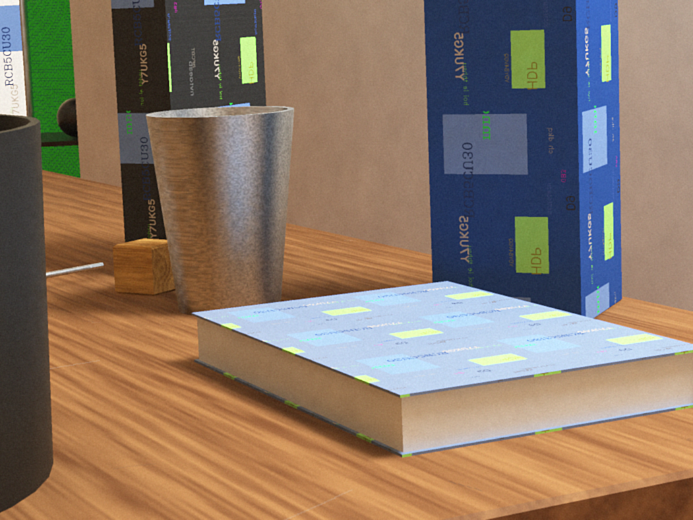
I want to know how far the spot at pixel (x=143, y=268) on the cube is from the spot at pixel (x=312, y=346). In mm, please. 268 millimetres.
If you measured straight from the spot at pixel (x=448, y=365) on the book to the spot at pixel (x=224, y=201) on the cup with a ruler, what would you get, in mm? 240 millimetres.
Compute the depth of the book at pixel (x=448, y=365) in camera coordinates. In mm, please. 605 millimetres.
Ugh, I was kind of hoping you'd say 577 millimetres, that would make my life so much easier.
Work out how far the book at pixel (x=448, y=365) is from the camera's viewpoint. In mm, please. 605 millimetres.
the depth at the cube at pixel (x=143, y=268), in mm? 895 millimetres.
